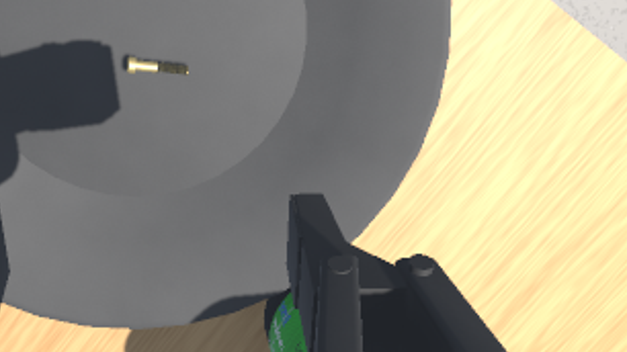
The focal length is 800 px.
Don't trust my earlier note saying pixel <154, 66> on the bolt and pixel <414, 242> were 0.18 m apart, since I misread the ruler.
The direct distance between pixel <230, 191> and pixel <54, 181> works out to 0.07 m.
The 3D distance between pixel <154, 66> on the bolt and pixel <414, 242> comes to 0.14 m.
